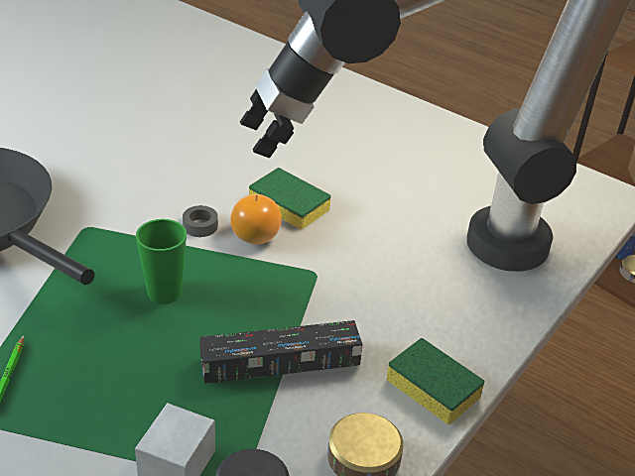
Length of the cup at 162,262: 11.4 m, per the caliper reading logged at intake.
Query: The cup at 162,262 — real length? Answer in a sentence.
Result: About 11.4cm, going by the photo. Is 11.4 m a typo?
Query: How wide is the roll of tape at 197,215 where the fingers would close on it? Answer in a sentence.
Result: I'd estimate 5cm.
